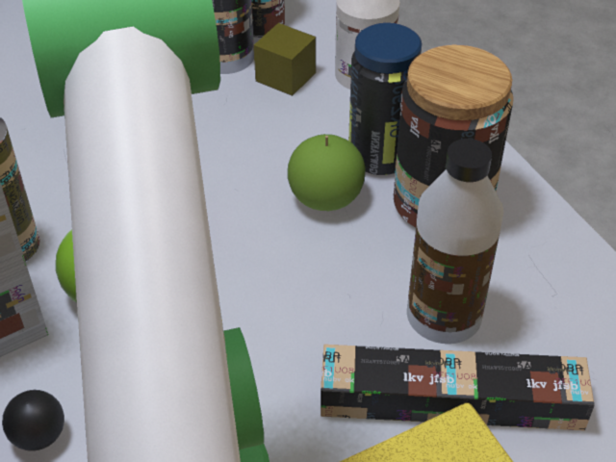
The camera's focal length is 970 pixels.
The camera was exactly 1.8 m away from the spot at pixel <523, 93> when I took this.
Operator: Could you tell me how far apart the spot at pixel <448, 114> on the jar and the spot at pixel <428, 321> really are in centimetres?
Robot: It comes to 13.4 cm.
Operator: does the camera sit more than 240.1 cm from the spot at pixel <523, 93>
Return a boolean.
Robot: false
